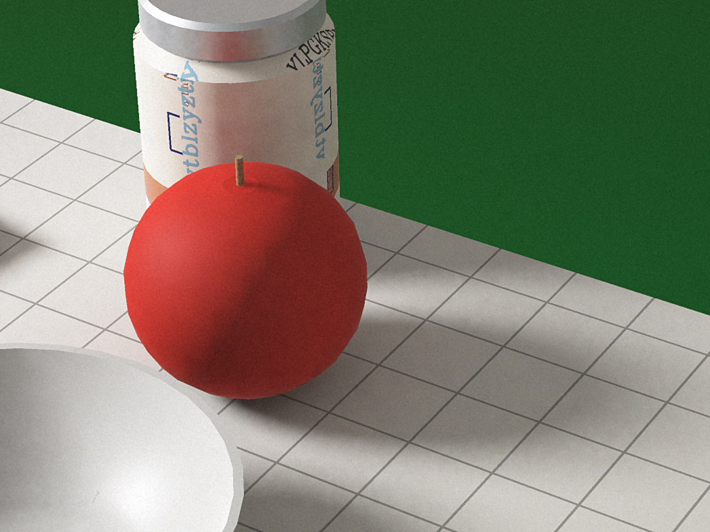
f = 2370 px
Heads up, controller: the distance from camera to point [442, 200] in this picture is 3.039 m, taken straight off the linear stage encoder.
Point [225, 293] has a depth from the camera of 0.843 m.
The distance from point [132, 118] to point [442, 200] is 0.472 m.
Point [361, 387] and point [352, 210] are 0.125 m apart.
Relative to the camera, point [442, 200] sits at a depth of 3.039 m.
